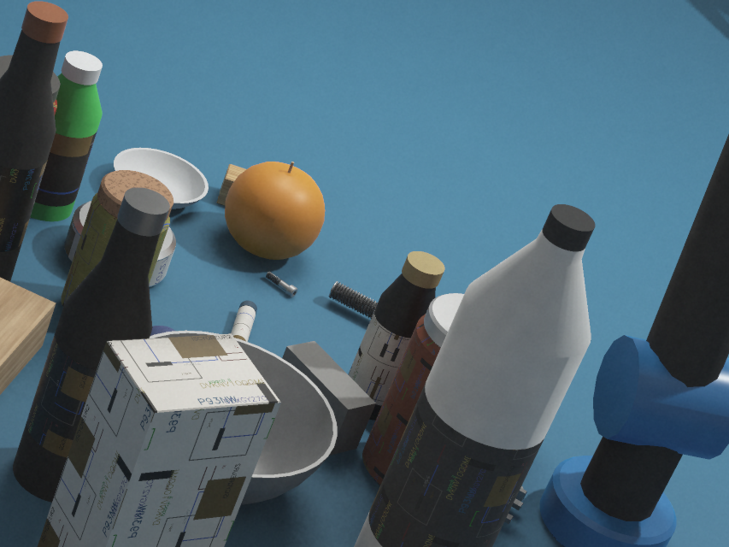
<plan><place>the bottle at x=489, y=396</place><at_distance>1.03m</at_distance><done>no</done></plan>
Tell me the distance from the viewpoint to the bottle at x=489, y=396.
Roughly 1.39m
